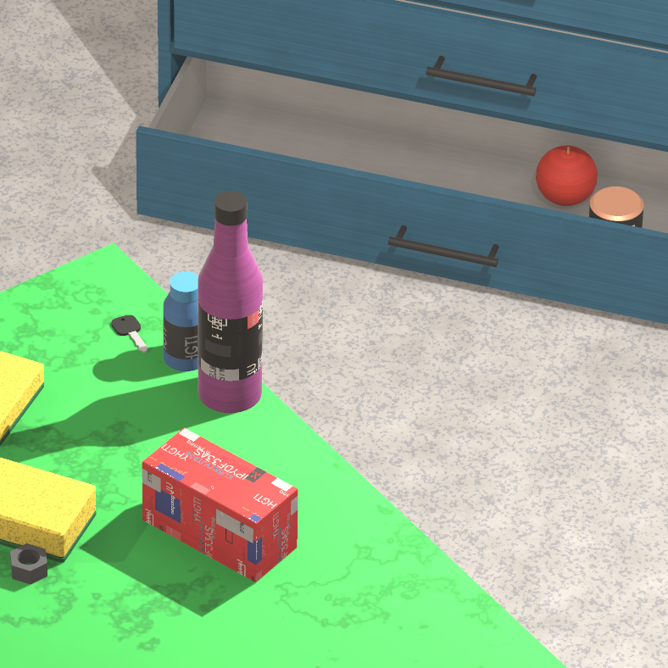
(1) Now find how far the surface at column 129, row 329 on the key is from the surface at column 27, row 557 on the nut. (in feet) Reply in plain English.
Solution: ~1.1 ft
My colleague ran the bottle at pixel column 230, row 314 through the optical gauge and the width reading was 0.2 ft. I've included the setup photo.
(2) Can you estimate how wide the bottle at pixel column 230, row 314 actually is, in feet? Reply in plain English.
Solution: 0.2 ft wide.
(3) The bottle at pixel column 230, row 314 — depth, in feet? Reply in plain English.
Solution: 16.2 ft from the camera.
